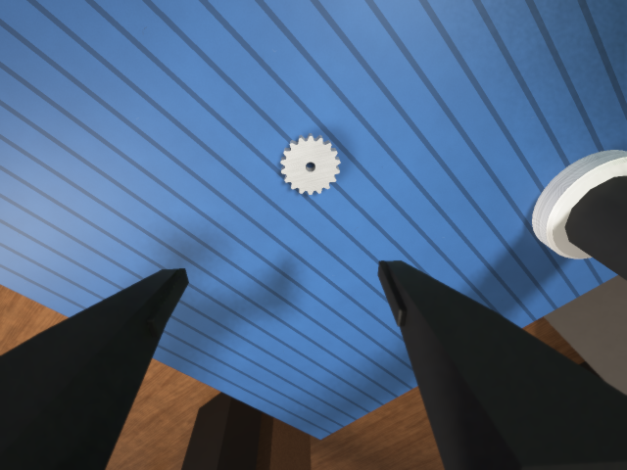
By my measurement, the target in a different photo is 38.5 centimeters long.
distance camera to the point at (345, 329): 31.6 centimeters
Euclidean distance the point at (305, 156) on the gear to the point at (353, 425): 240.6 centimeters
